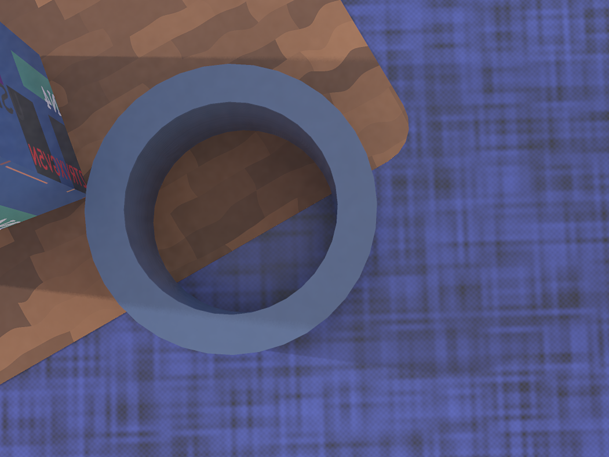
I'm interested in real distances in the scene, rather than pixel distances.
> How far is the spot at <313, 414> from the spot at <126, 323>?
8.6 centimeters.
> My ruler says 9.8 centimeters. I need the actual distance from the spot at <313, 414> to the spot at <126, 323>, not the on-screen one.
9.8 centimeters.
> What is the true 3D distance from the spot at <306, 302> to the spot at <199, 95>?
9.6 centimeters.
